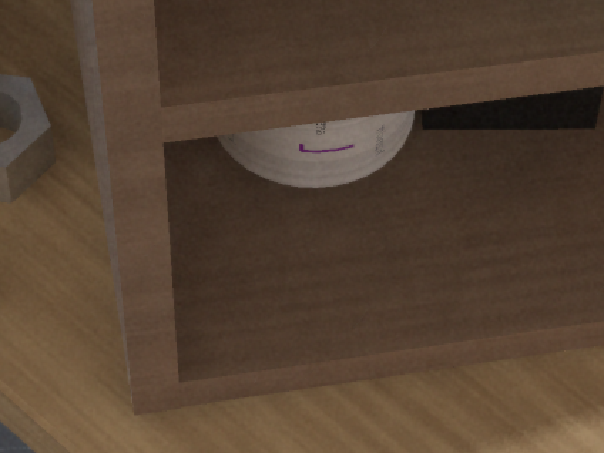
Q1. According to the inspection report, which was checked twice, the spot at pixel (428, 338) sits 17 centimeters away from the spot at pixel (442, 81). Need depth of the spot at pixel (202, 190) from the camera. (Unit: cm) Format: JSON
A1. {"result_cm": 91.6}

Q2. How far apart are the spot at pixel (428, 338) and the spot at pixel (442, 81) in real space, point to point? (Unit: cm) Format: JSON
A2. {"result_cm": 17}

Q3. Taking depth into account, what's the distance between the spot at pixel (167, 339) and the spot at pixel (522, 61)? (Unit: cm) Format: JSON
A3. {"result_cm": 19}

